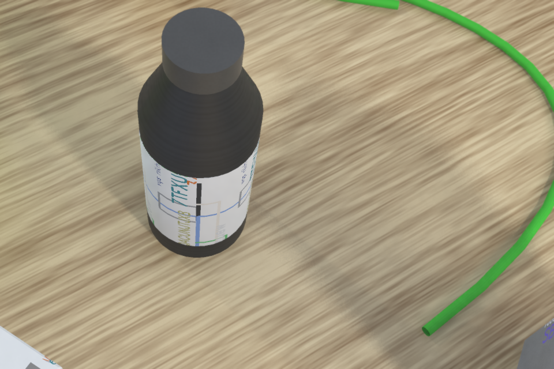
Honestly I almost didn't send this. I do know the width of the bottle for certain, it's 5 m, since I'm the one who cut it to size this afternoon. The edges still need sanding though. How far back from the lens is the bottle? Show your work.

5 m can't be right, so I'll go by the picture.
Real size ≈ 5.0 cm
Opposite edges: (139, 137), (261, 127)
Size in the image = √((261 − 139)² + (137 − 127)²) = 122 px
Focal length ≈ 780 px
Depth = focal length × real size ÷ size in the image = 780 × 5.0 ÷ 122 = 32.0 cm
